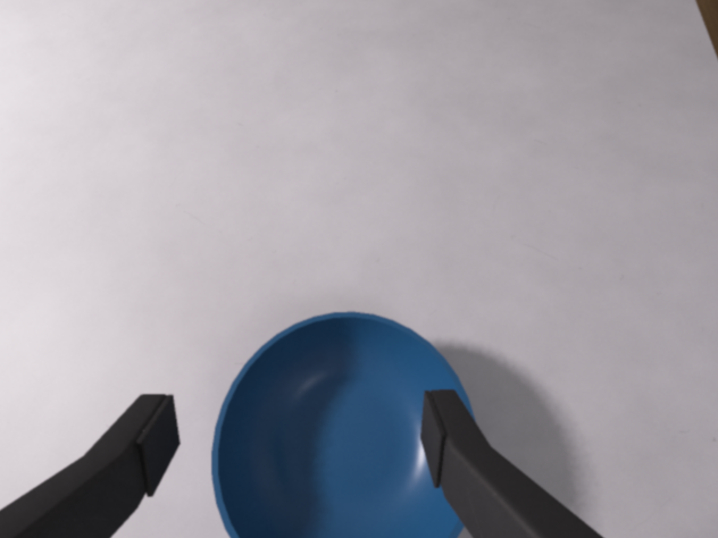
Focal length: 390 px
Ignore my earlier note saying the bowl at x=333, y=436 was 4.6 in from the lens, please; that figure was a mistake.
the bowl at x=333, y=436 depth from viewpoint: 8 in
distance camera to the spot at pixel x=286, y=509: 7.3 in
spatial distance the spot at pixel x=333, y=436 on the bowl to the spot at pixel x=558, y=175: 9 in
